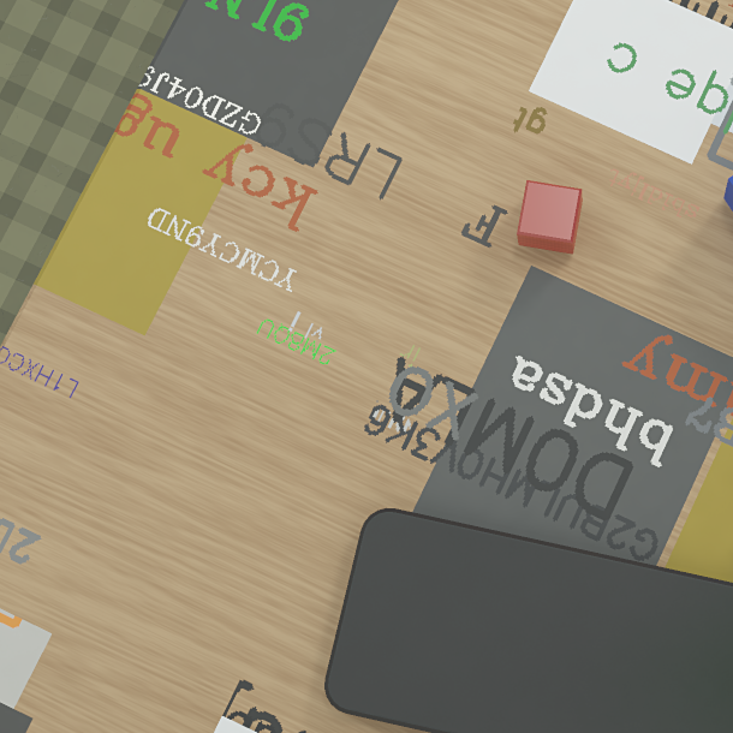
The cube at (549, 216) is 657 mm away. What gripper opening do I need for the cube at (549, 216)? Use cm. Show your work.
Depth ≈ 65.7 cm (from the question)
Opposite edges: (520, 212), (578, 221)
Span in the image = sqrt((578 - 520)^2 + (221 - 212)^2) = 59 px
Focal length ≈ 2140 px
Actual span = depth * span in the image / focal length = 65.7 * 59 / 2140 = 1.8 cm
